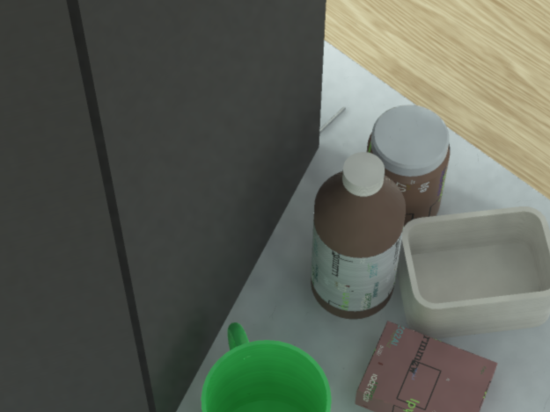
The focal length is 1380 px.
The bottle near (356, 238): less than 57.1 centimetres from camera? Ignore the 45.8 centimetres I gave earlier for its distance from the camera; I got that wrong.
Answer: no
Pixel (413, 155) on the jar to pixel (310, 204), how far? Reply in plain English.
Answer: Somewhere around 13.1 centimetres.
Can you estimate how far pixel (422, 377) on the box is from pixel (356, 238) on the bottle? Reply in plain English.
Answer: roughly 13.2 centimetres
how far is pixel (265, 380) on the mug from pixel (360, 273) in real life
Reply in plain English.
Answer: Just about 10.9 centimetres.
